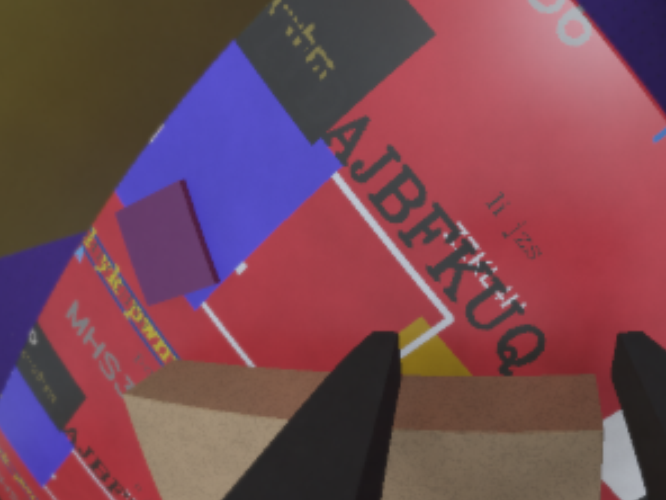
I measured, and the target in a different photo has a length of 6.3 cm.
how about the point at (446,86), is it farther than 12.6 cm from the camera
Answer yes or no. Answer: yes
